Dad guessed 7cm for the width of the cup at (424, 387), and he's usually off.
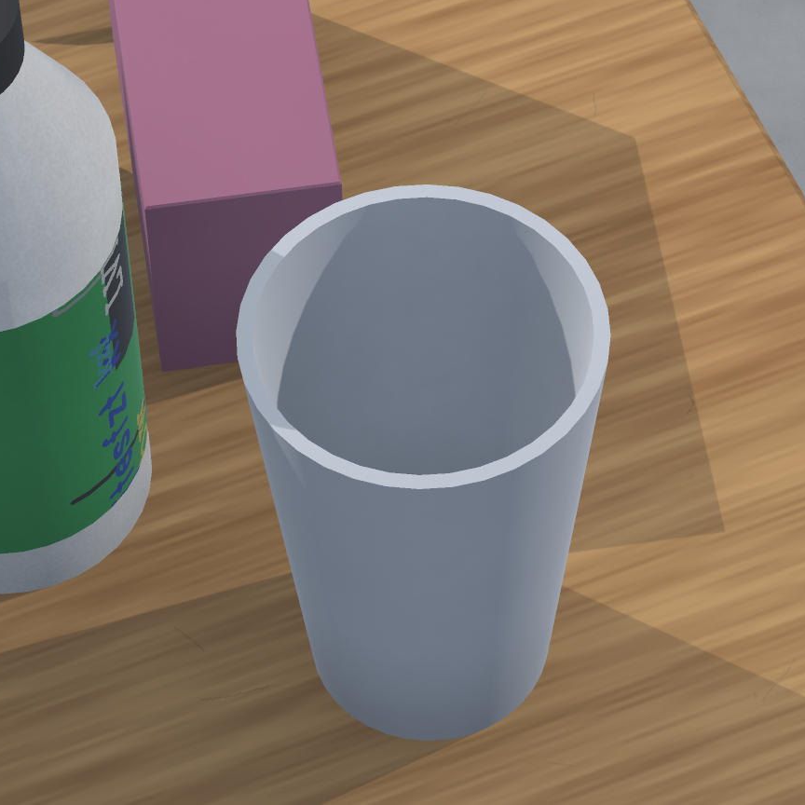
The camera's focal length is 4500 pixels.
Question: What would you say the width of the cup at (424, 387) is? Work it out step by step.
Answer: Depth ~ 82.7 cm
Edges: (273, 499), (595, 418)
Size in pixels = sqrt((595 - 273)**2 + (499 - 418)**2) = 332 px
Physical size = depth * size in pixels / focal length = 82.7 * 332 / 4500 = 6.1 cm
